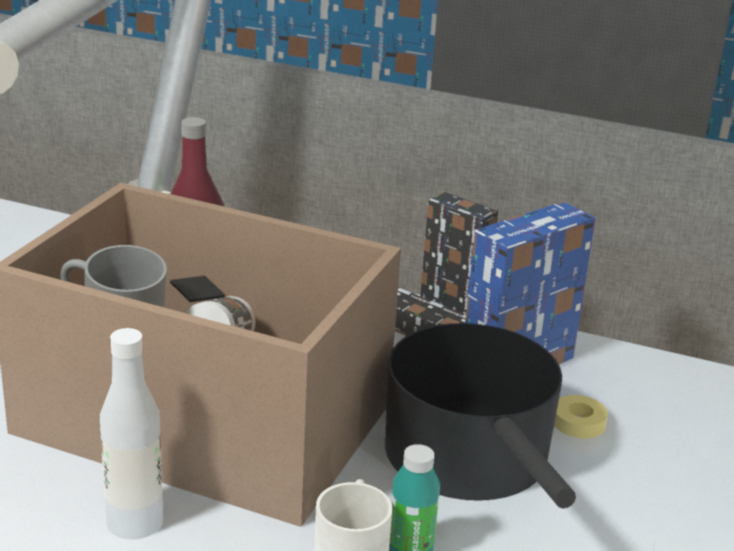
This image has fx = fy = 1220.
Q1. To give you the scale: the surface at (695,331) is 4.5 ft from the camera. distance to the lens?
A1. 4.5 ft.

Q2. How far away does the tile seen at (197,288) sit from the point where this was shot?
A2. 3.5 ft.

